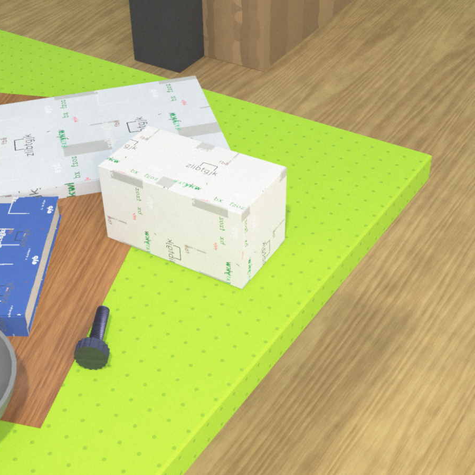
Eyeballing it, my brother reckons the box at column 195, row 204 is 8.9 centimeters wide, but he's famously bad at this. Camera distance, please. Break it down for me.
Actual size ≈ 9.7 cm
Edge pixels: (173, 261), (208, 144)
Apparent size = sqrt((208 - 173)^2 + (261 - 144)^2) = 122 px
Focal length ≈ 840 px
Distance from the camera = focal length * actual size / apparent size = 840 * 9.7 / 122 = 66.8 cm
